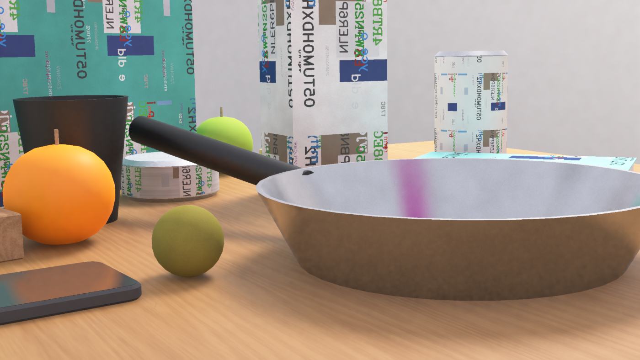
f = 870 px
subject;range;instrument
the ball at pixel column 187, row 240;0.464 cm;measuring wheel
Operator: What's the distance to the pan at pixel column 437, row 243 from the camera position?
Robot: About 0.41 m
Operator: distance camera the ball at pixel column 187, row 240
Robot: About 0.464 m, going by the photo. Is 0.464 cm a typo?
